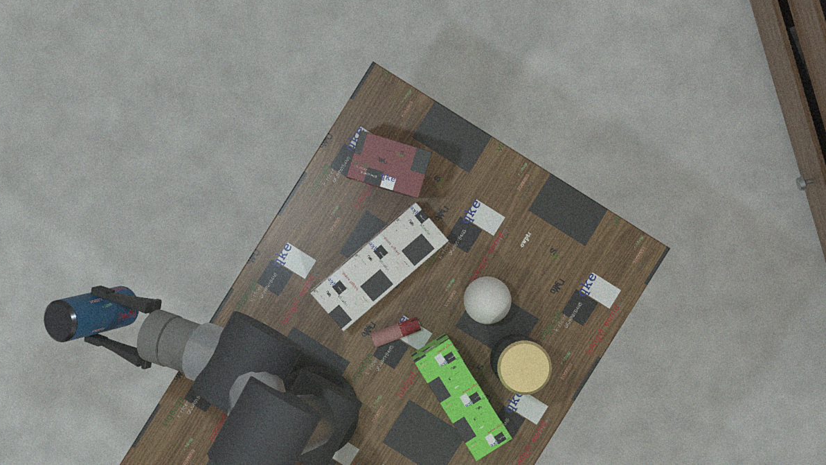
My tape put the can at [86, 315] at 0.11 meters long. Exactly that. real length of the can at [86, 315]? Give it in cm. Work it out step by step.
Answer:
Actual span: about 11.0 cm, as given
Answer: 11.0 cm
